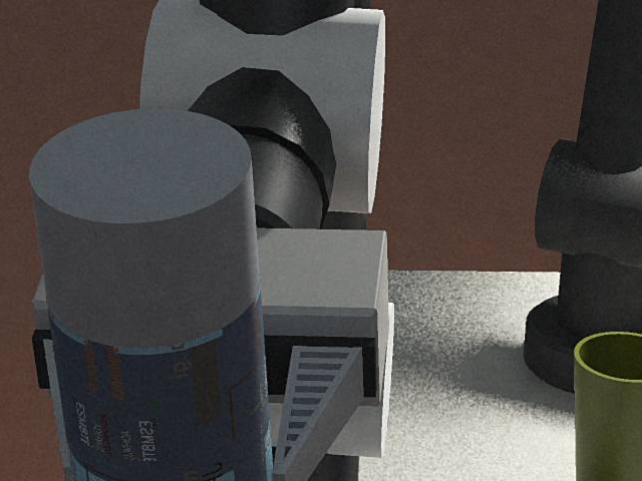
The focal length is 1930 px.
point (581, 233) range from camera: 52 in
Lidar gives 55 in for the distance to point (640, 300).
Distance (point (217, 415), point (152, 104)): 9 in
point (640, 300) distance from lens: 55 in
